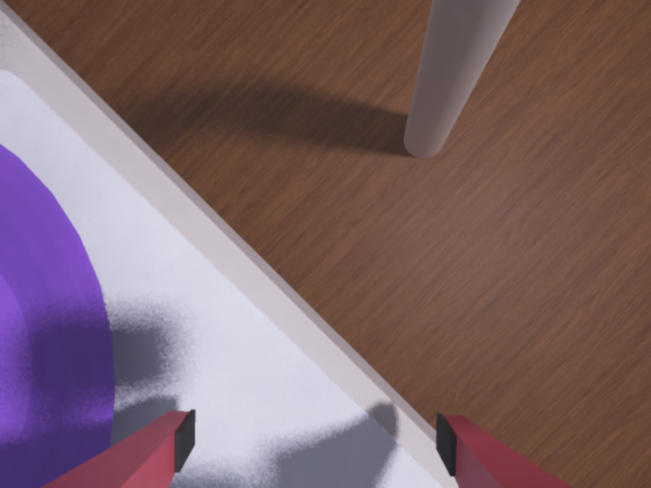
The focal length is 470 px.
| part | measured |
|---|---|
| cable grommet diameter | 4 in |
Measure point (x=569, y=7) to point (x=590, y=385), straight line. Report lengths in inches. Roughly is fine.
33
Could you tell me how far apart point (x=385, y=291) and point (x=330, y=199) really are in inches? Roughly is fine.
10
